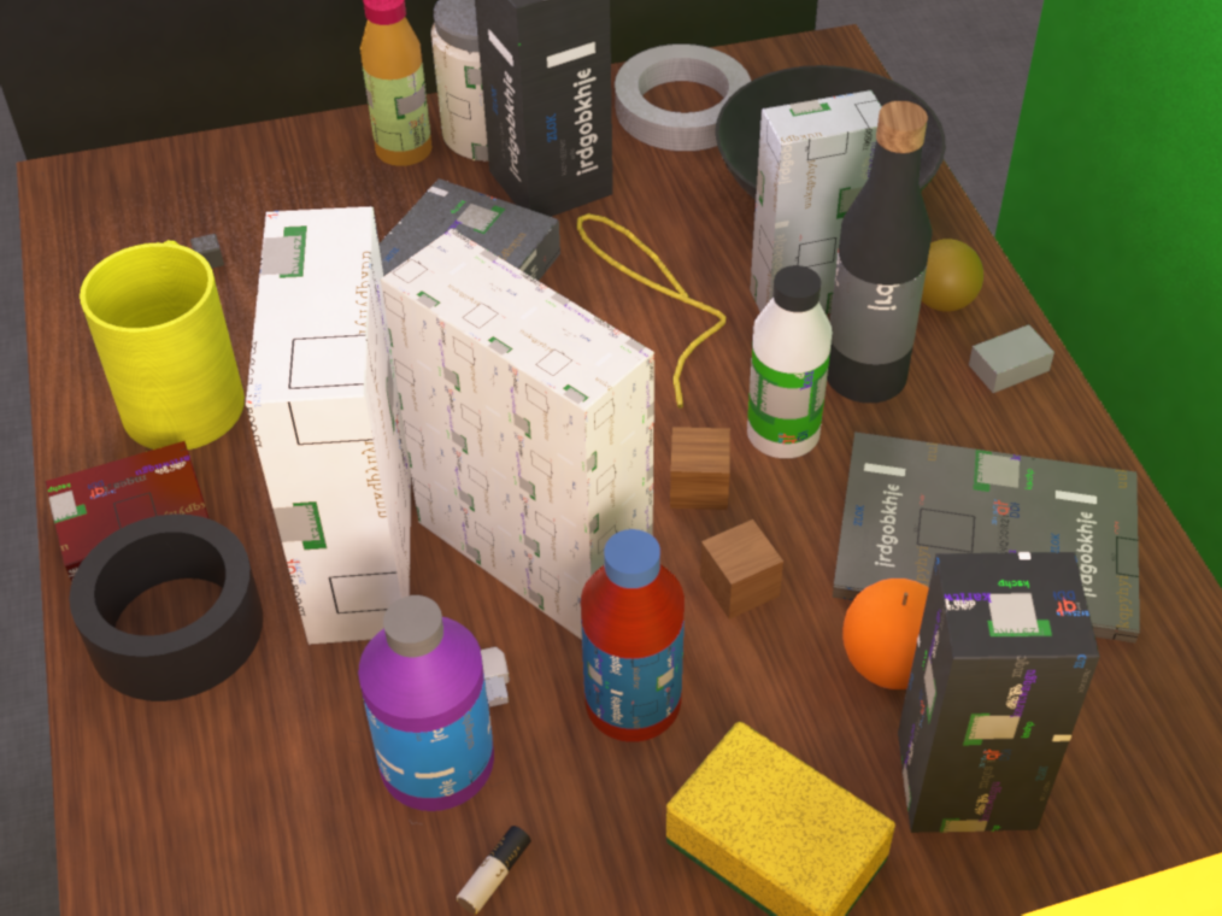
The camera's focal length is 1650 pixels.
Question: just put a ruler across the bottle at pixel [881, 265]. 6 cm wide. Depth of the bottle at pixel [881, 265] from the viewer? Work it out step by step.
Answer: True size ≈ 6.0 cm (from the question)
Edge pixels: (839, 244), (927, 259)
Size in pixels = √((927 - 839)² + (259 - 244)²) = 89 px
Depth = focal length · true size / size in pixels = 1650 · 6.0 / 89 = 111.2 cm
